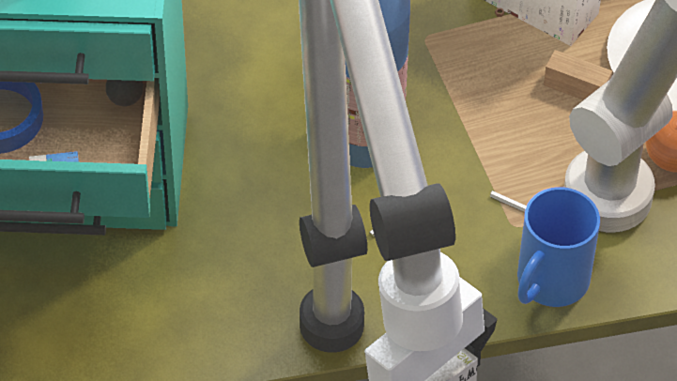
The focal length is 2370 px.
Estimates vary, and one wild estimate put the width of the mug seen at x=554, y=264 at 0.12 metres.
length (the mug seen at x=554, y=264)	0.13 metres
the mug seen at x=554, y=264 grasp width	0.08 metres
